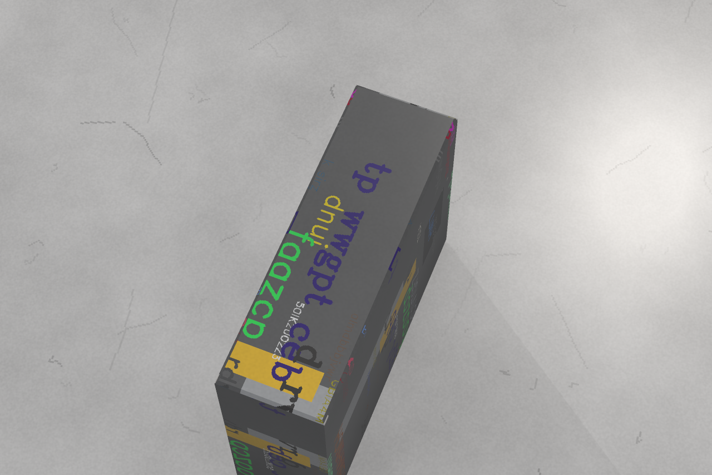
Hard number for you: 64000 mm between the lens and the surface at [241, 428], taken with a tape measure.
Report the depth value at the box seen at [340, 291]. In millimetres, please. 370 mm from the camera.
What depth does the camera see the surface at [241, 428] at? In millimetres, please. 64000 mm can't be right. It looks like about 383 mm.
